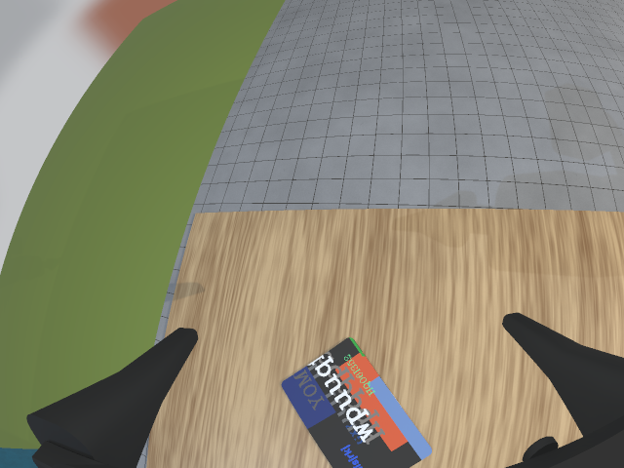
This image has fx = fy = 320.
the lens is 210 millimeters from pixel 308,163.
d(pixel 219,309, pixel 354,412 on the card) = 101 millimeters
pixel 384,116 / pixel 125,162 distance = 2093 millimeters
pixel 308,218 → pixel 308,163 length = 43 millimeters
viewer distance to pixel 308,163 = 210 millimeters
